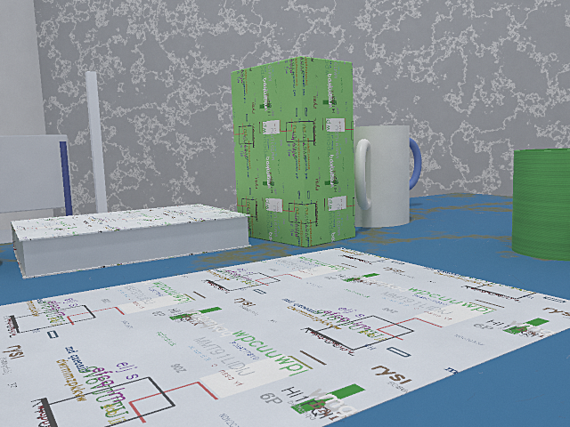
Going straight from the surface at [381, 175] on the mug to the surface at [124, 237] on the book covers 25.9 centimeters.
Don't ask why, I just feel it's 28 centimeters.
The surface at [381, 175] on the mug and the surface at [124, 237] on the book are 25.9 centimeters apart.
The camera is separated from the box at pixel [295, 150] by 42.7 centimeters.
